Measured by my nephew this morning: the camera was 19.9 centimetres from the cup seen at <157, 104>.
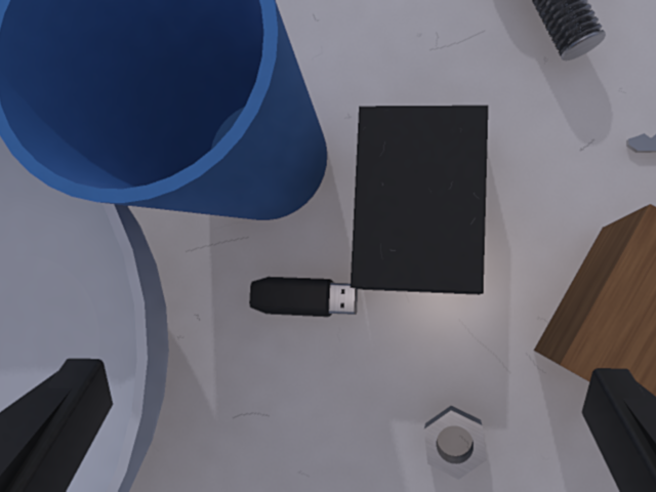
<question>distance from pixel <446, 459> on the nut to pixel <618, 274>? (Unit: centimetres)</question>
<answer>I get 9 centimetres.</answer>
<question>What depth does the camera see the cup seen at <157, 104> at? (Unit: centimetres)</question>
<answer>That's 19.9 centimetres.</answer>
